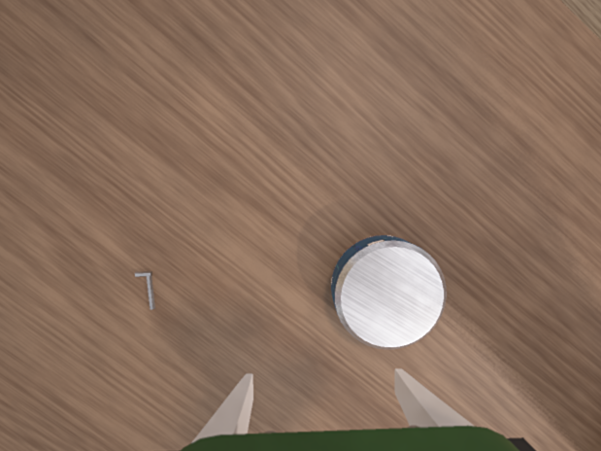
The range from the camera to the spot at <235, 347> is 28.4 cm.
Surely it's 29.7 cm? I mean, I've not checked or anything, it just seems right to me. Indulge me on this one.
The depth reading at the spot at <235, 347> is 28.4 cm.
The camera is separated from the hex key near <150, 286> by 27.2 cm.
